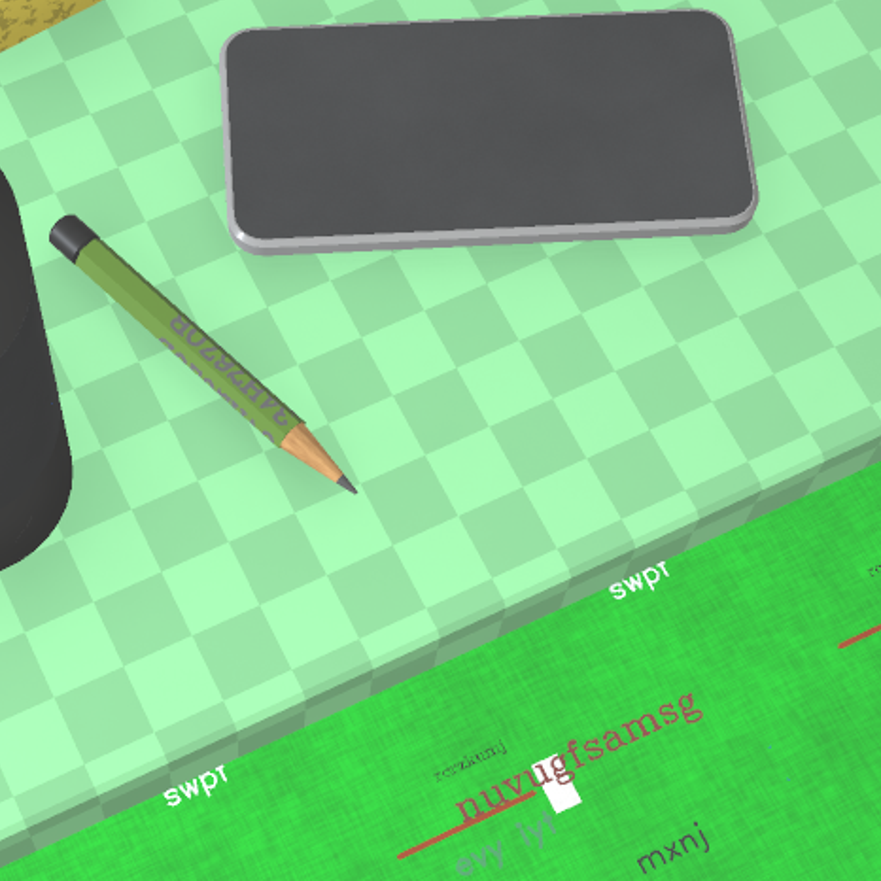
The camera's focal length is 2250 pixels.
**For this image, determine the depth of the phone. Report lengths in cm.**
65.4 cm

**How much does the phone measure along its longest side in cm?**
15.2 cm

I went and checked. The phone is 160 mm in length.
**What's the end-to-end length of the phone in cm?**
16 cm

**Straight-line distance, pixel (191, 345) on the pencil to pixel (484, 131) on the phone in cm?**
11.5 cm

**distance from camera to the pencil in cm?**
65.6 cm

